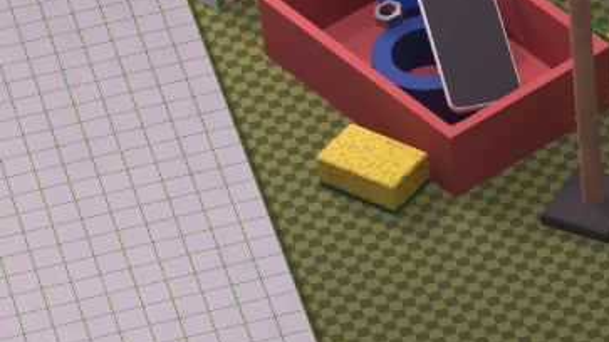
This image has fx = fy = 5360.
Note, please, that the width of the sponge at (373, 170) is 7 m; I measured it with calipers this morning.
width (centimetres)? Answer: I think there's been a mix-up: it looks like 7 cm, not 7 m.
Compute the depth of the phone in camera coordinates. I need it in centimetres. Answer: about 519 cm
